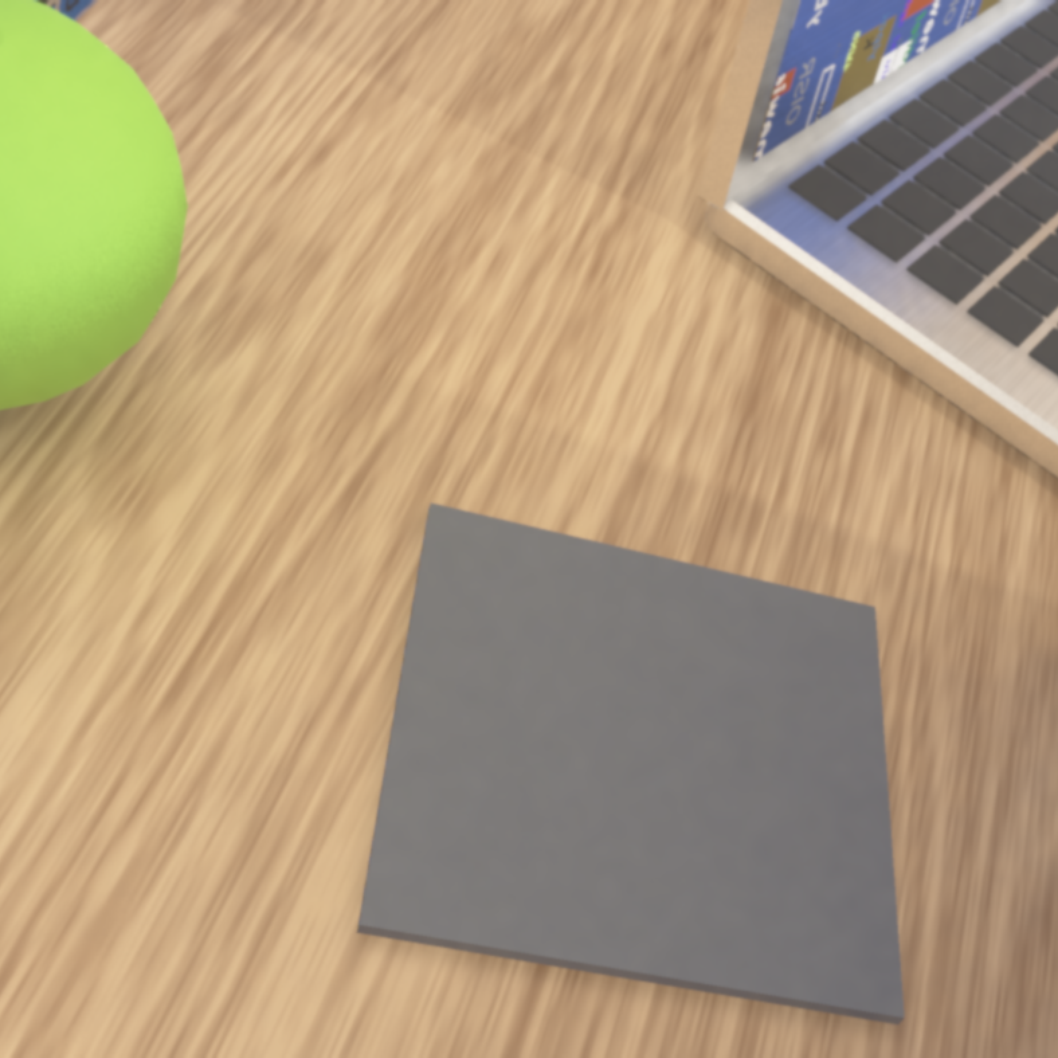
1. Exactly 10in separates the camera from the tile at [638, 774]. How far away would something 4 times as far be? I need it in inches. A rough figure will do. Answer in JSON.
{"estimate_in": 40}
